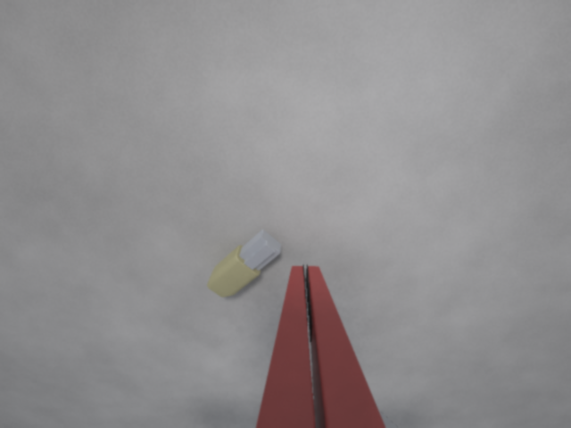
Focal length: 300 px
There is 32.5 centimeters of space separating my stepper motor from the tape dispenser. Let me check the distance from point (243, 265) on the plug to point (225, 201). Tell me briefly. Roughly 2.9 centimeters in a straight line.
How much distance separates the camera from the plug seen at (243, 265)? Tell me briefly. 13.5 centimeters, roughly.
